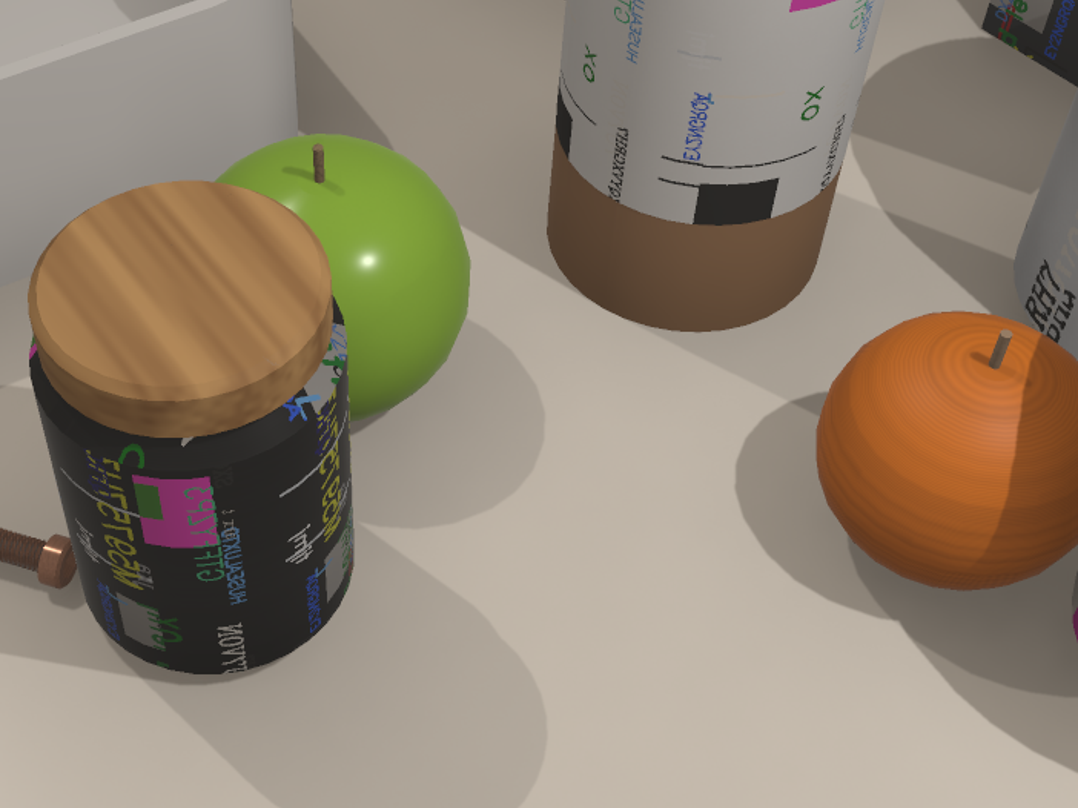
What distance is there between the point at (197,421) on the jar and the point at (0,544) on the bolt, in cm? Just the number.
10.5
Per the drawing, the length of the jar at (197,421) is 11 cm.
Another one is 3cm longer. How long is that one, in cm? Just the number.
14
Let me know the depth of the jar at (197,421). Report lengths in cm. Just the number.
32.7
